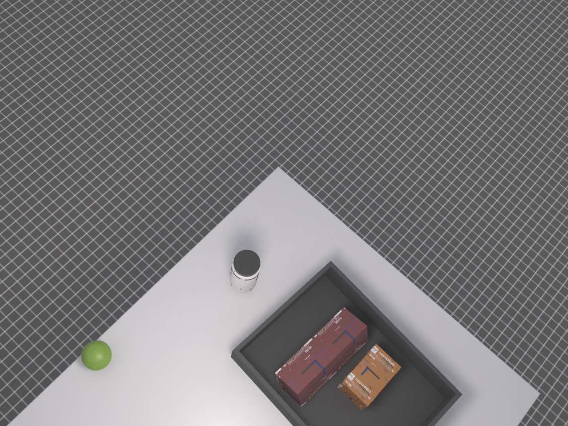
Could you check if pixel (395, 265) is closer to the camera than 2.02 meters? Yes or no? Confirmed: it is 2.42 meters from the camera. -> No
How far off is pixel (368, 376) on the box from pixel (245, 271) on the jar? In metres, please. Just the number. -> 0.35
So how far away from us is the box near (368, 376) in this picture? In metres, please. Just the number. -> 1.43
